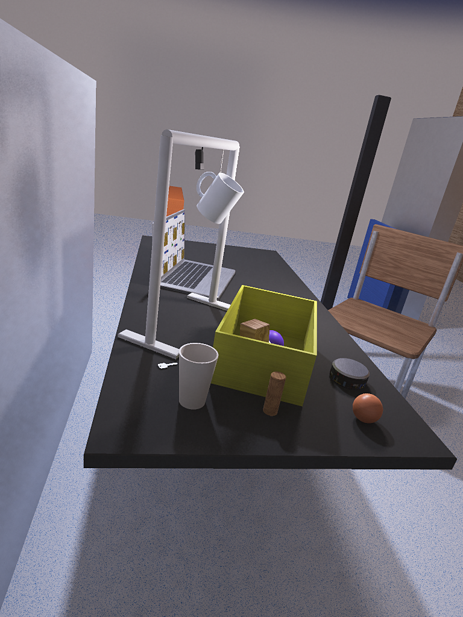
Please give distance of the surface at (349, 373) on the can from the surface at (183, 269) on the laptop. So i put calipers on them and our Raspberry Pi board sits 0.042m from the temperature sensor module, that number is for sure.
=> 0.756m
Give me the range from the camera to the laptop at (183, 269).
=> 1.413m
